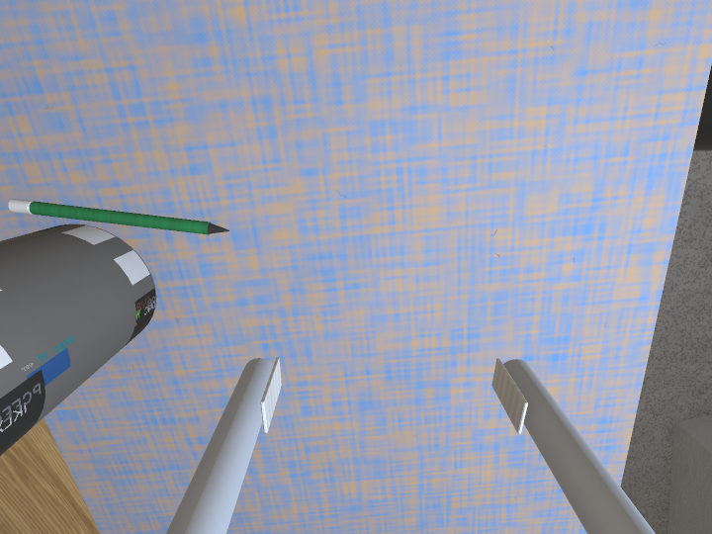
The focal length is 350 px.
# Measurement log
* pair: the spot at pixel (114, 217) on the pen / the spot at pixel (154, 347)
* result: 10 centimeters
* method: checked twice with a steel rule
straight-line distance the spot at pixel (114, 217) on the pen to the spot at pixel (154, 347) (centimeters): 10
